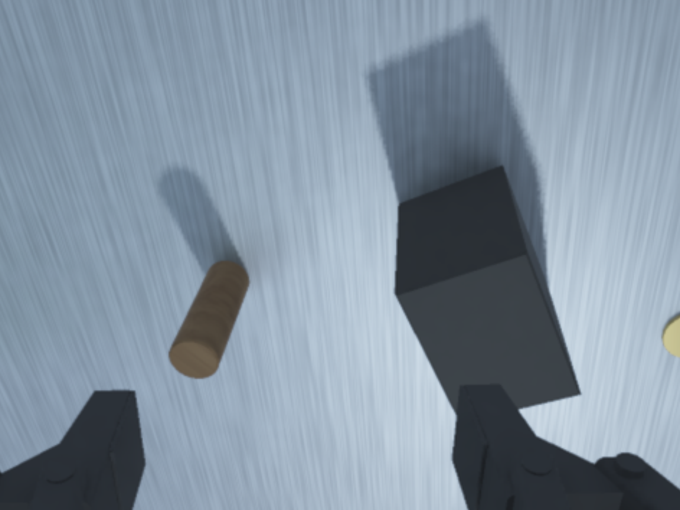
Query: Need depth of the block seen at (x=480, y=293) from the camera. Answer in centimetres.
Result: 20.7
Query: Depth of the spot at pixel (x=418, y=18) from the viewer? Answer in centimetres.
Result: 22.8
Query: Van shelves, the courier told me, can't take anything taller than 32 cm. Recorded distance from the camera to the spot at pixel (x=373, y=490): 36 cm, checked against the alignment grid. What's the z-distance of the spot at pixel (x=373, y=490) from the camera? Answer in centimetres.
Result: 36
